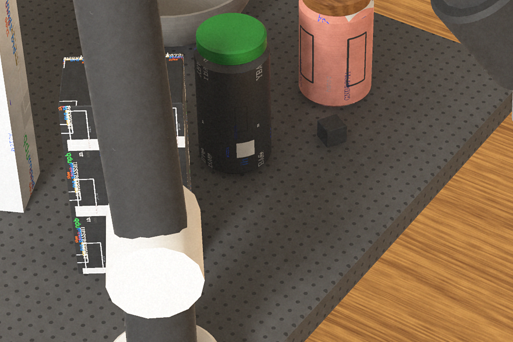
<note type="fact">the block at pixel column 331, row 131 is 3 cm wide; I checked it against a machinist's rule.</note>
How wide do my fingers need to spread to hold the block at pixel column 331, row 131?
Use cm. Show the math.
Real span = 3.0 cm (as stated)
So the width is 3.0 cm.
